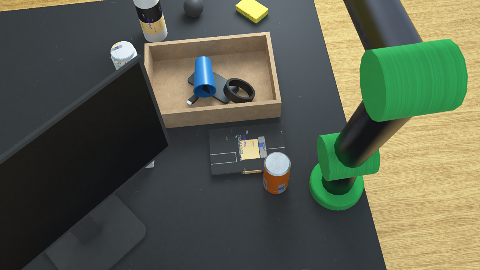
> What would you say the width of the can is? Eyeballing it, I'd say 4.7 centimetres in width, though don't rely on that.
~6.2 centimetres
